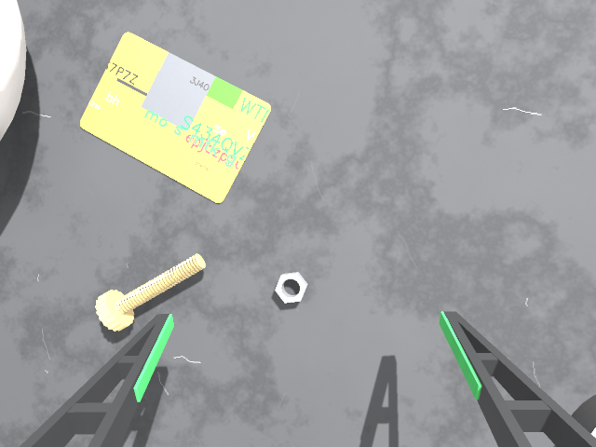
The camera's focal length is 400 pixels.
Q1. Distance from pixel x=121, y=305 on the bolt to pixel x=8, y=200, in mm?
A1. around 88 mm

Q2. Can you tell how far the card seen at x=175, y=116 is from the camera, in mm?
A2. around 199 mm

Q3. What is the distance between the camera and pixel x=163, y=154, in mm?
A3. around 200 mm

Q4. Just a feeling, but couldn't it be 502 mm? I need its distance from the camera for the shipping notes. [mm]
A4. around 200 mm

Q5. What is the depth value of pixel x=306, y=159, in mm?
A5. around 192 mm

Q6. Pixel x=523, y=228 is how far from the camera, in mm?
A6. around 179 mm

